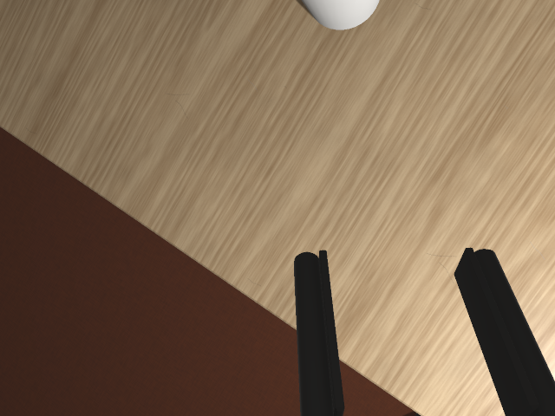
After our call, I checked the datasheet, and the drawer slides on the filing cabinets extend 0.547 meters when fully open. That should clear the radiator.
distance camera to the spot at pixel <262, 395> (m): 1.078
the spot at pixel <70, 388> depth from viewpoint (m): 1.193
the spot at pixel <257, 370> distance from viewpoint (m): 1.079
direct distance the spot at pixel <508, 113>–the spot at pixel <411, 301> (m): 0.157
